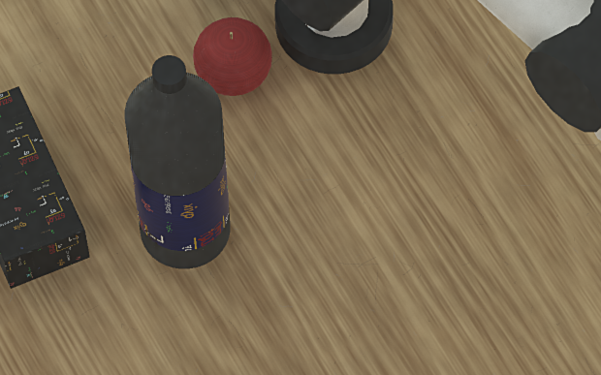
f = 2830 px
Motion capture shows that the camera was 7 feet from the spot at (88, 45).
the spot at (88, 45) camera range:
7 feet
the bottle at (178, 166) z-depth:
6 feet
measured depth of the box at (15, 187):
7 feet
